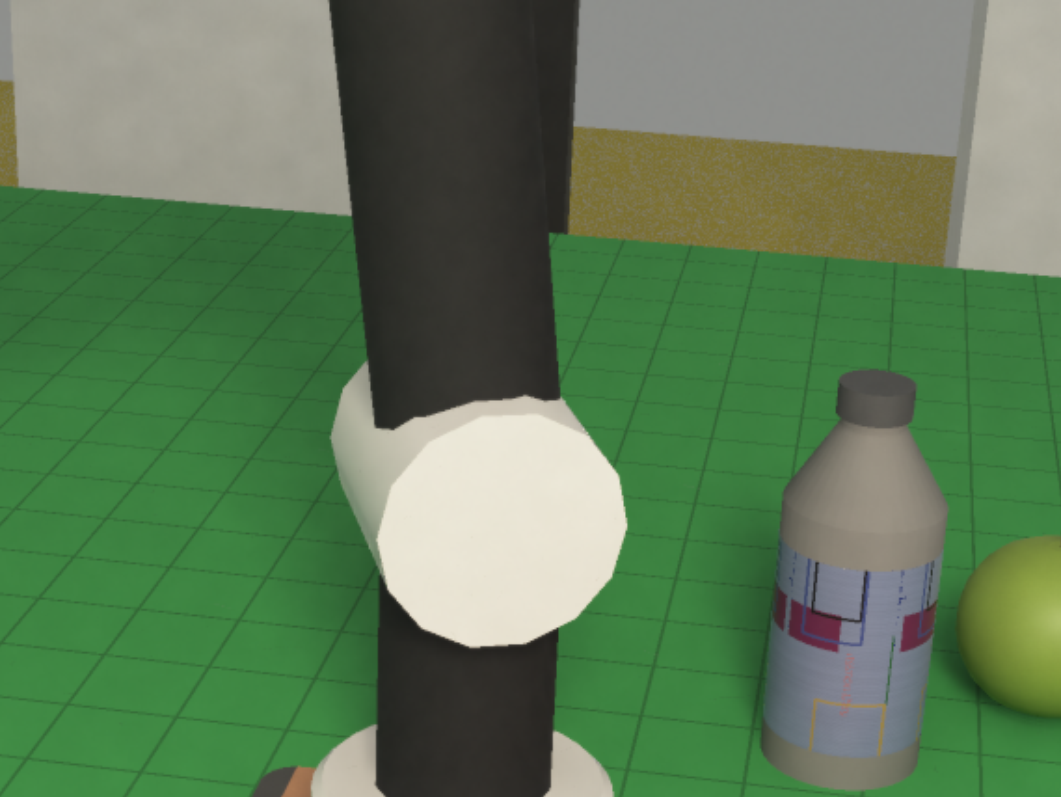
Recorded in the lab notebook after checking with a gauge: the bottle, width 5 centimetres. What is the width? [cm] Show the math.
Physical size = 5.0 cm (given)
There's nothing to calculate: the width is 5.0 cm.
